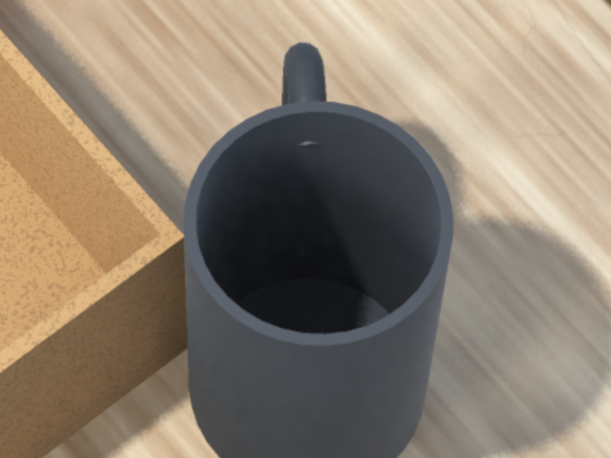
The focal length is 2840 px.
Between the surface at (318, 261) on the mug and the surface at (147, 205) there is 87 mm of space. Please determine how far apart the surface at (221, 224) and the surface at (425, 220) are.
64 mm

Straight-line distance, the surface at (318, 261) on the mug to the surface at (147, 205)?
87 mm

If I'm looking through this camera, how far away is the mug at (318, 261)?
912 mm

